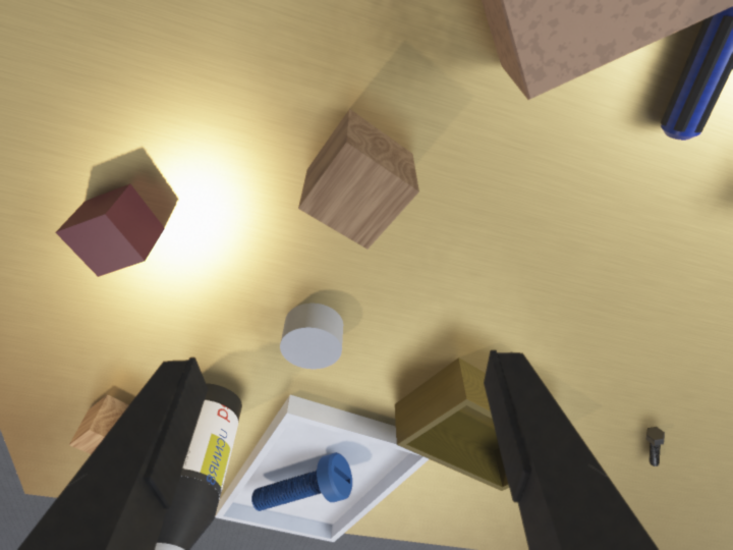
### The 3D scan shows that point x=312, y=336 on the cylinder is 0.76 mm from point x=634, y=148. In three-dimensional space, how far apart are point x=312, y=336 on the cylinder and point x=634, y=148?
About 203 mm, going by the photo. Is 0.76 mm a typo?

